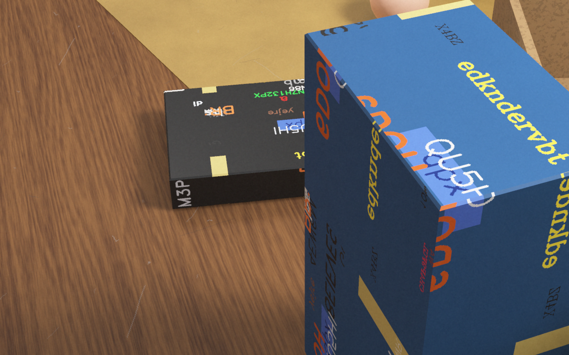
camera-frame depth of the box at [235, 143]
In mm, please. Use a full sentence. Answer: Along the camera's viewing axis, the box at [235, 143] is 514 mm out.
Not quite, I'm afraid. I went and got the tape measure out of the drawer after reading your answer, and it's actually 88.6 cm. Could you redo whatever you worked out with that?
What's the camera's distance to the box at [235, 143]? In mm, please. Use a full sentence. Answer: The camera sees the box at [235, 143] at a depth of 886 mm.
